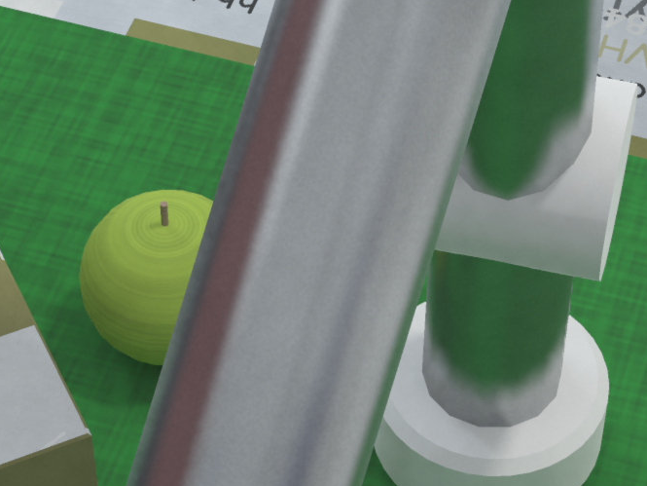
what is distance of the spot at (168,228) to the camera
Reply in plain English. The depth of the spot at (168,228) is 31.9 inches.
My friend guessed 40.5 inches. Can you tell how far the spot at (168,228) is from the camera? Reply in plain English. The camera depth at the spot at (168,228) is 31.9 inches.
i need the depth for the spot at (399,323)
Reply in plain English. The spot at (399,323) is at a depth of 18.9 inches.
